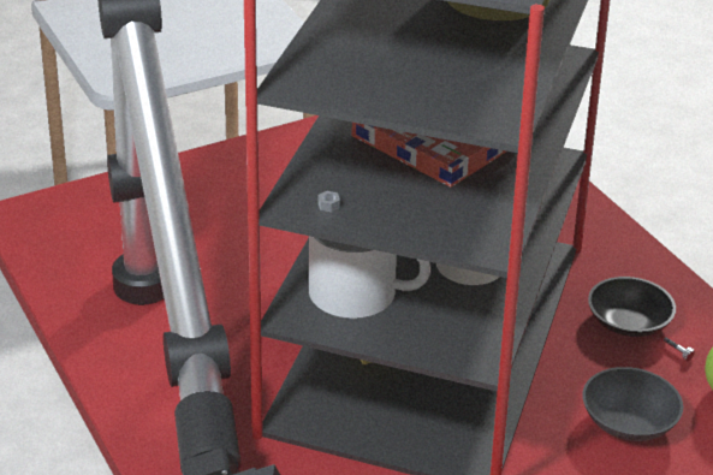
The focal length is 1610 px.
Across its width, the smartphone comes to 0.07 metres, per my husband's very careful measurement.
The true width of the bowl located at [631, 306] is 0.1 metres.
